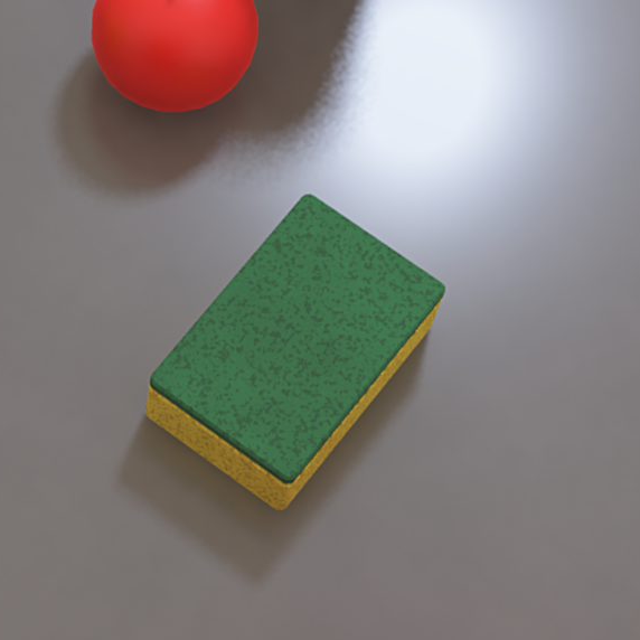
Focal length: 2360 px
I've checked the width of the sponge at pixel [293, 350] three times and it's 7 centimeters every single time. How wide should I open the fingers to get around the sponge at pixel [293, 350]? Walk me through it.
Actual span ~ 7.0 cm (as stated)
There's nothing to calculate: the width is 7.0 cm.
